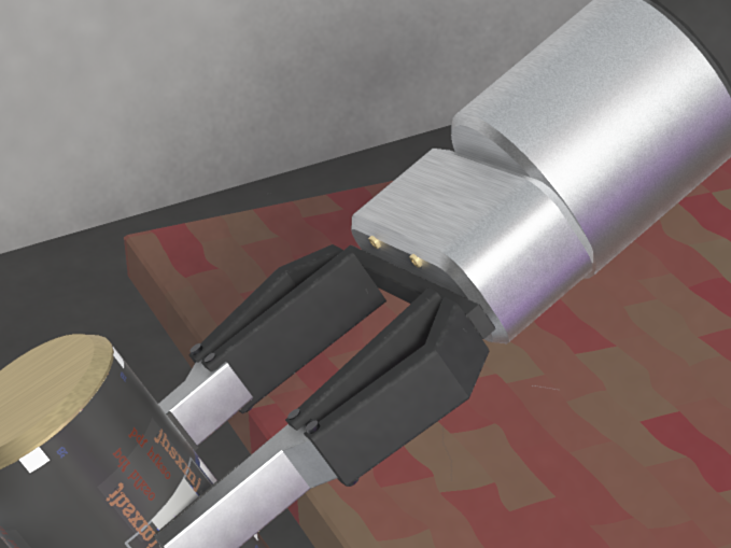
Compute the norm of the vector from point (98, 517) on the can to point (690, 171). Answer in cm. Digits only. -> 23.1
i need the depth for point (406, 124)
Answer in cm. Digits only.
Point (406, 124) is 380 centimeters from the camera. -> 380
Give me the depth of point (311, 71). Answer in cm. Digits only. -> 366.4
